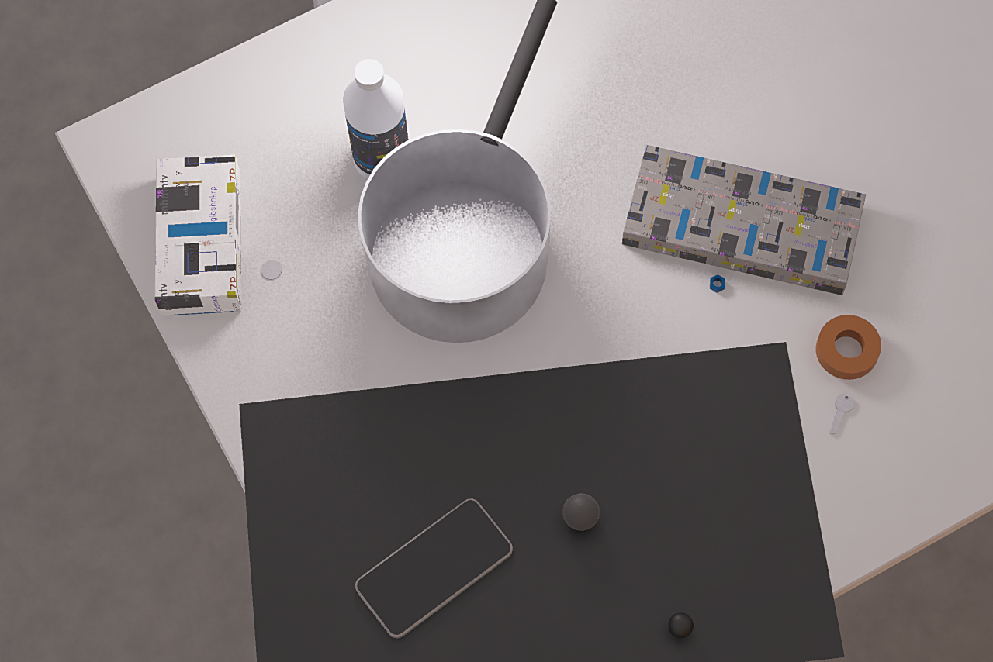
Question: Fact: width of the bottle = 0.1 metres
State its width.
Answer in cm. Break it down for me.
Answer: Actual span = 10.0 cm (your figure)
Answer: 10.0 cm
